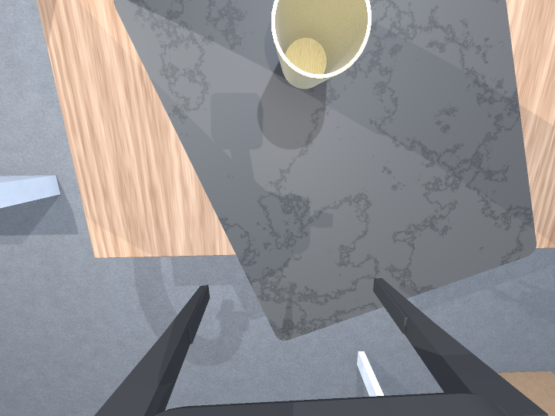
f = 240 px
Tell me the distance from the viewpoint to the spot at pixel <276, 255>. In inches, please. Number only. 14.2
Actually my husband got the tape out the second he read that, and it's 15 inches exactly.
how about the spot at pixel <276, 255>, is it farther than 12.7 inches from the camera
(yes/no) yes
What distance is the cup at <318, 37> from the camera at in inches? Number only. 11.6
